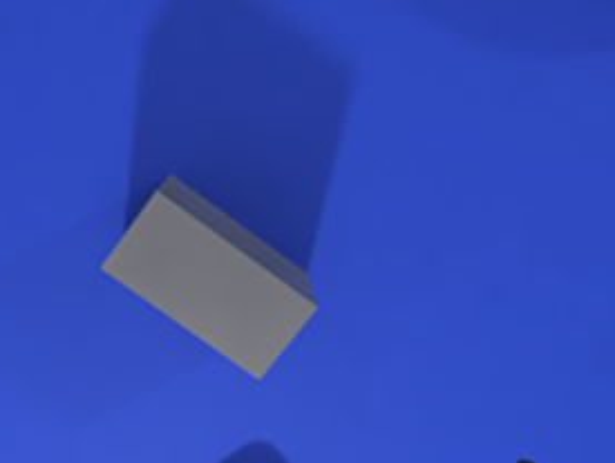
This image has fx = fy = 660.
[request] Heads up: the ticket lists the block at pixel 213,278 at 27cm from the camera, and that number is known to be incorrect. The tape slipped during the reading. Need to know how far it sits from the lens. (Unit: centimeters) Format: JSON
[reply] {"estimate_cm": 20}
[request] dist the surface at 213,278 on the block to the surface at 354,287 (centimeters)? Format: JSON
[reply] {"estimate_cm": 6}
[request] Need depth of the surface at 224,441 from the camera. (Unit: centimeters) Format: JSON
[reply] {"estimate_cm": 26}
